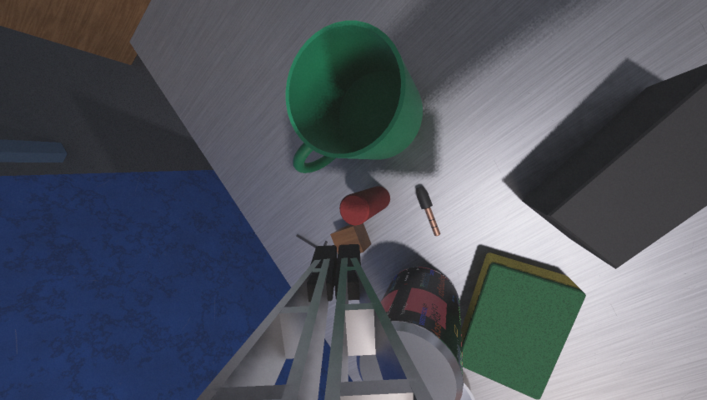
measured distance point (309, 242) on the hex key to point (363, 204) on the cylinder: 13.7cm
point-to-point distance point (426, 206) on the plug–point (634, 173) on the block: 13.9cm
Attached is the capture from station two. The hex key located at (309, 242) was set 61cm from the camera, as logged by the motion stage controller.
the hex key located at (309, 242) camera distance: 61cm
